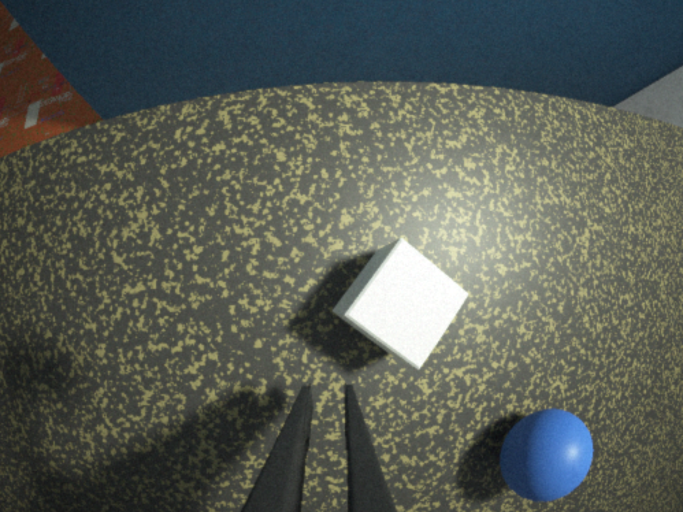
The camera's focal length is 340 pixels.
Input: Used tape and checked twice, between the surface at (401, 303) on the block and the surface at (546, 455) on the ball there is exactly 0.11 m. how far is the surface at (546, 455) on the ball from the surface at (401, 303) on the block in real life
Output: 0.11 m
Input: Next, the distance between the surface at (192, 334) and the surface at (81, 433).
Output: 0.1 m
